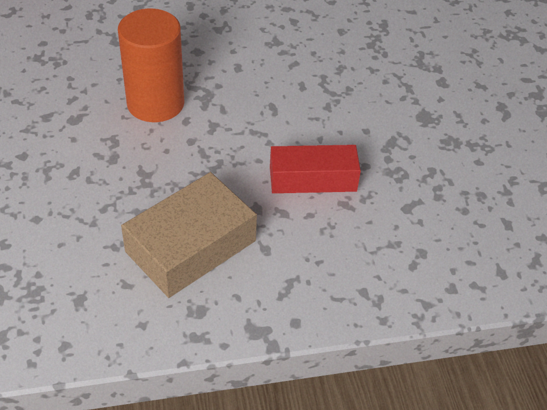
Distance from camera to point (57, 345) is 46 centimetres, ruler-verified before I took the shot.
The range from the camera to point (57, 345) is 46 centimetres.
